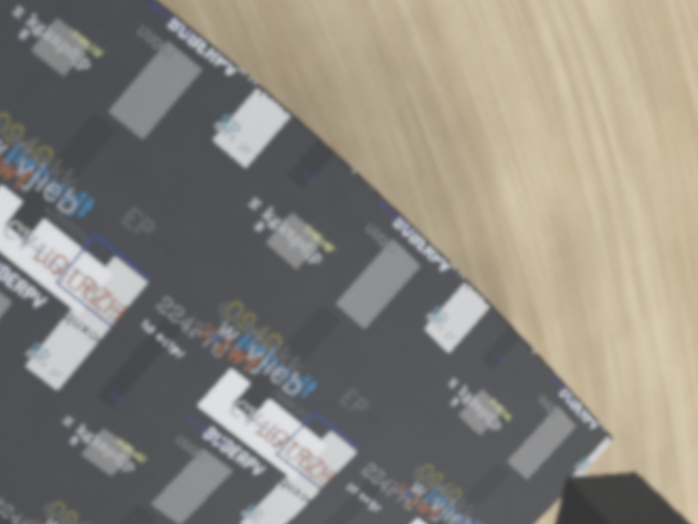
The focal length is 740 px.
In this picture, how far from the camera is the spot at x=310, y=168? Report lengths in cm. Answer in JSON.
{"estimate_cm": 14.2}
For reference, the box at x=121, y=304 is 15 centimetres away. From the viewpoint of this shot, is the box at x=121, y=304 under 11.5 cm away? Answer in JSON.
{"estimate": false}
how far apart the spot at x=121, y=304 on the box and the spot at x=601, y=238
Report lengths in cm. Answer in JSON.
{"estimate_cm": 16.9}
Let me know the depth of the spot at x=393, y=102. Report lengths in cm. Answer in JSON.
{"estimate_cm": 22.1}
